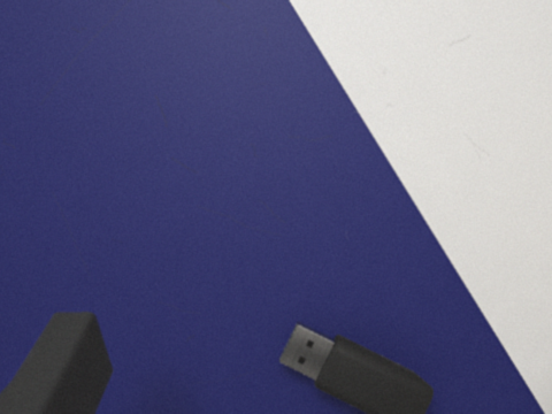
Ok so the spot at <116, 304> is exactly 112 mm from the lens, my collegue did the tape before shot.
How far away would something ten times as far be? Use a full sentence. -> That comes to 1120 mm.
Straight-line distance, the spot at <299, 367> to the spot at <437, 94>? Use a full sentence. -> Between the spot at <299, 367> and the spot at <437, 94>, the distance is 66 mm.
